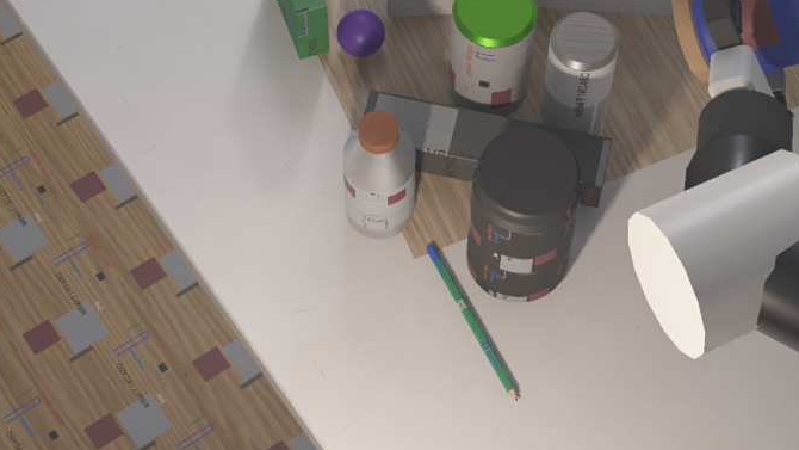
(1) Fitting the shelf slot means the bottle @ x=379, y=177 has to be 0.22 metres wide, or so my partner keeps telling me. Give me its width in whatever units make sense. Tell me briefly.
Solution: Edge to edge, the bottle @ x=379, y=177 spans 0.05 metres.
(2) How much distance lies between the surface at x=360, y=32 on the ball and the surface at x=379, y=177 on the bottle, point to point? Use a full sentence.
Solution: The vector from the surface at x=360, y=32 on the ball to the surface at x=379, y=177 on the bottle has a length of 0.18 metres.
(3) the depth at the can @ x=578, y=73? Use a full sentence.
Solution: Relative to the camera, the can @ x=578, y=73 sits at a depth of 1.43 metres.
